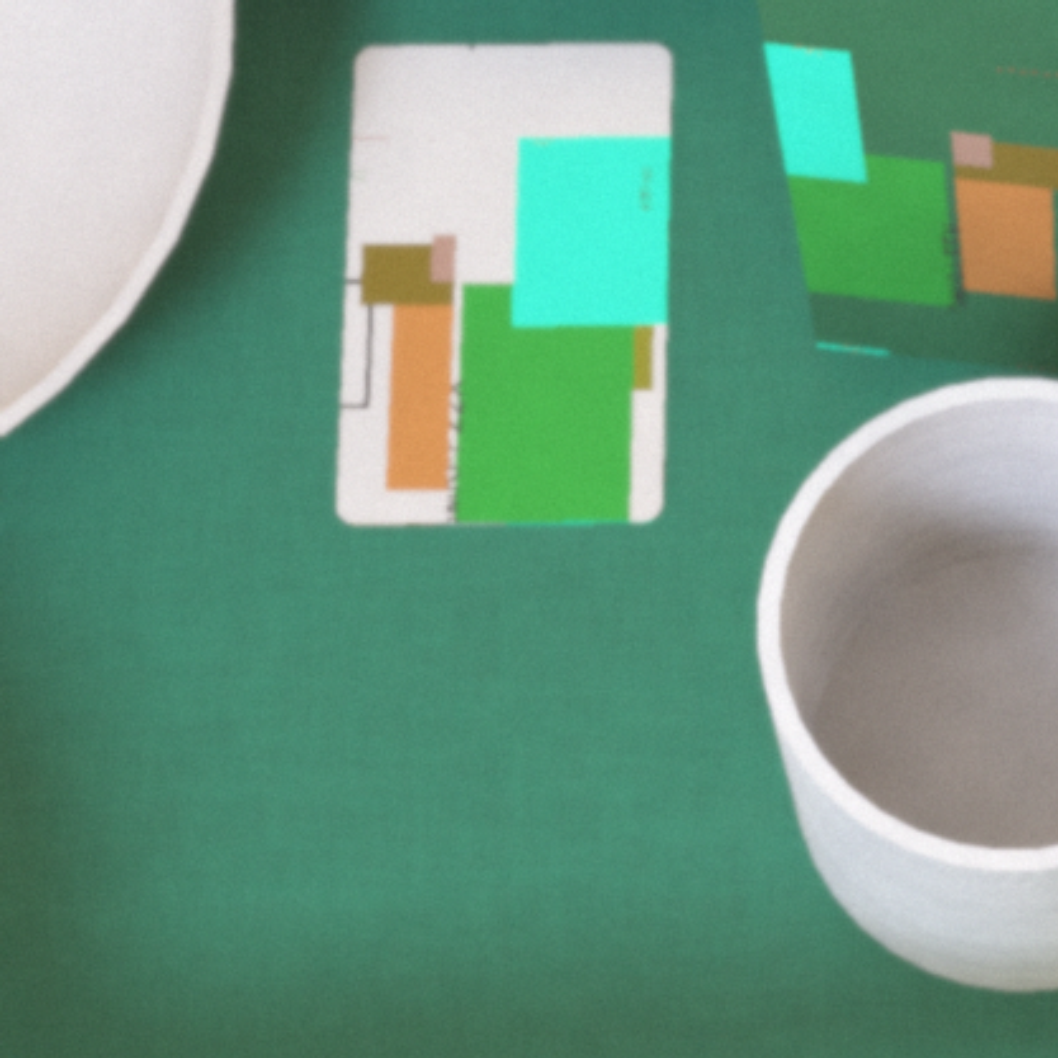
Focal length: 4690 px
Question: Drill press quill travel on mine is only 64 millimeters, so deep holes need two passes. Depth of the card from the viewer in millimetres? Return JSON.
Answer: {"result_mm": 790}

